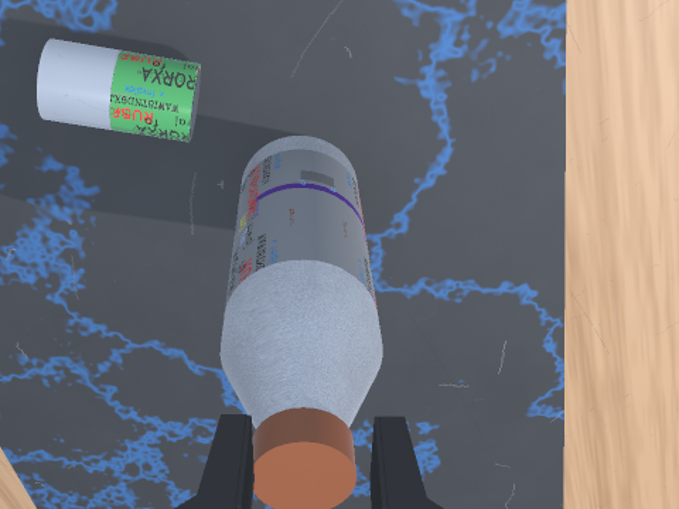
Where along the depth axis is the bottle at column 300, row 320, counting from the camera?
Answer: 23.1 centimetres
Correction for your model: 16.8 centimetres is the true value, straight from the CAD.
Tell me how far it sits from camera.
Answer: 16.8 centimetres
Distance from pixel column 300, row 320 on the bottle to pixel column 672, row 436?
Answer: 23.8 centimetres
